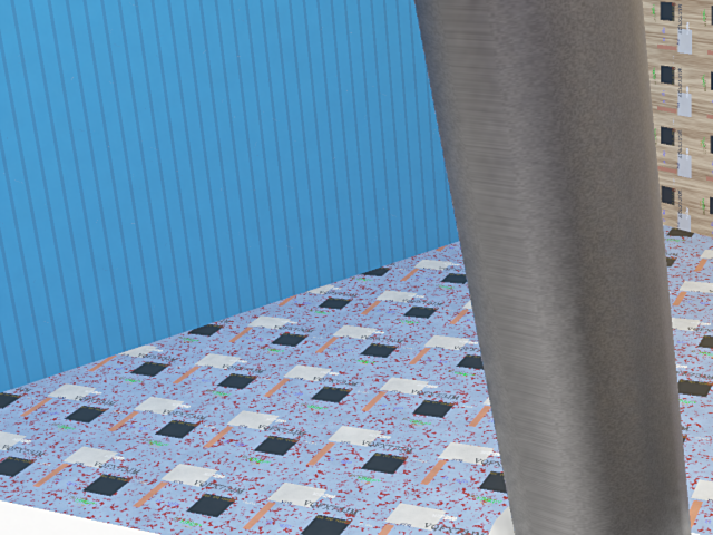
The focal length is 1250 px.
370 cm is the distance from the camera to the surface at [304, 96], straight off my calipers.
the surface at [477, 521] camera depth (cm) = 254.3
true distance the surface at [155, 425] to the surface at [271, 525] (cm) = 60.3
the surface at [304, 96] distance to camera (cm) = 370
